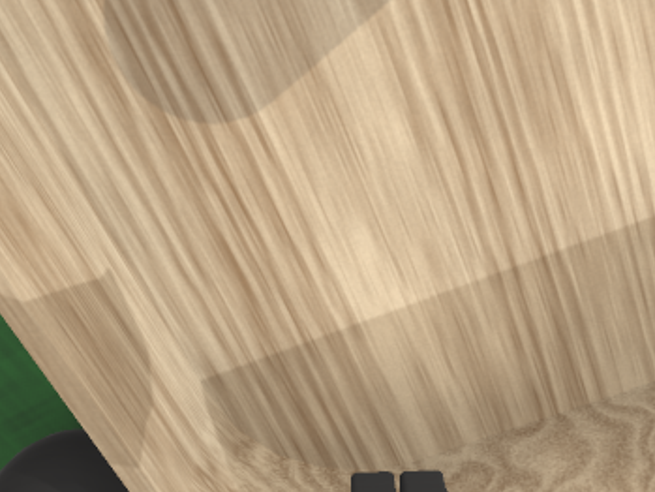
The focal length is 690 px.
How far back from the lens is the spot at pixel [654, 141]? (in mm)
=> 138 mm
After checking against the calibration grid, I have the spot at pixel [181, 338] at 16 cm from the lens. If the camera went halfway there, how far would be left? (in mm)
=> 80 mm
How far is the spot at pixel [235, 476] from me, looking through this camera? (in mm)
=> 159 mm
